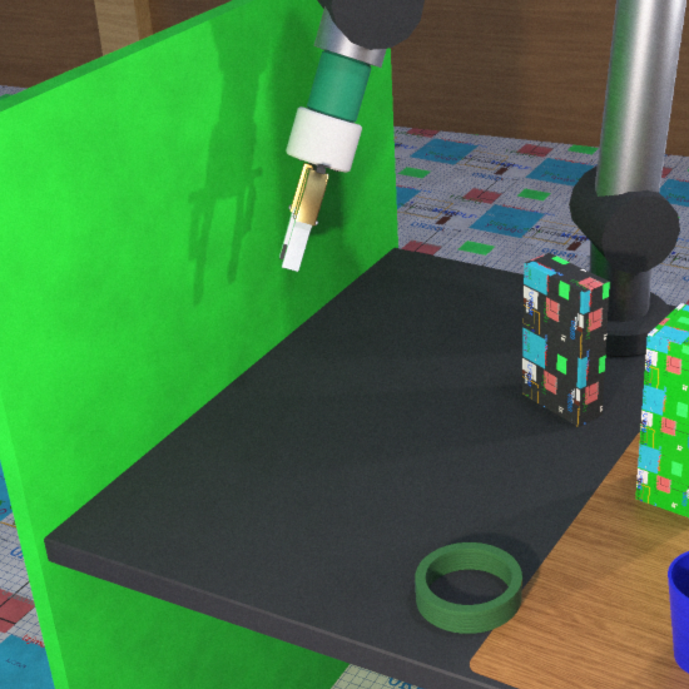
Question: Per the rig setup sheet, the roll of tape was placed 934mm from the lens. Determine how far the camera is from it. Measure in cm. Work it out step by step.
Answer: Distance ≈ 93.4 cm (as stated)
Answer: 93.4 cm
